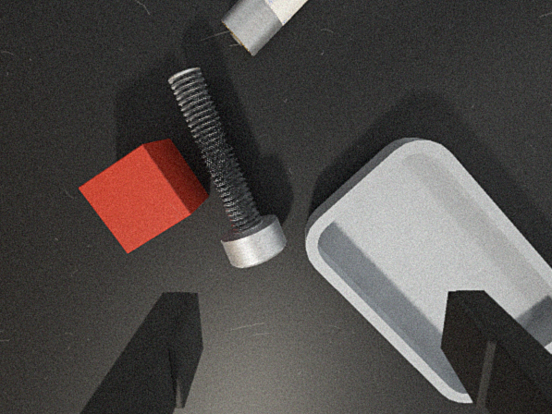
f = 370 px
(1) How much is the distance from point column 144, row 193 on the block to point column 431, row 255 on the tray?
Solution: 0.186 metres
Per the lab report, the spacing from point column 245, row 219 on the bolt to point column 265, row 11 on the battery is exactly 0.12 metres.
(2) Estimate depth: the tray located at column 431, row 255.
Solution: 0.256 metres
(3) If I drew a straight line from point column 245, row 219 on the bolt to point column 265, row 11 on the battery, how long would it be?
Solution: 0.12 metres
